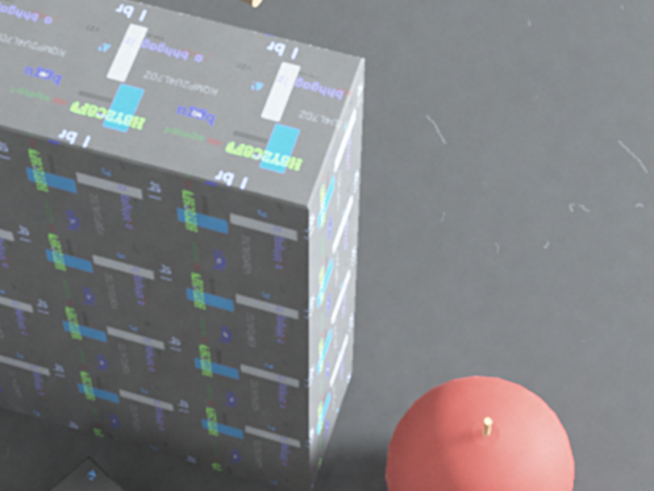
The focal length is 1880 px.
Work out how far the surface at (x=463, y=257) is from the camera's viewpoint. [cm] 80.4 centimetres.
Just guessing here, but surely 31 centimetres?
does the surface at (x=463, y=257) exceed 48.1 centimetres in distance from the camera Yes.
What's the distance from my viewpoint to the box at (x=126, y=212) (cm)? 59.5 centimetres.
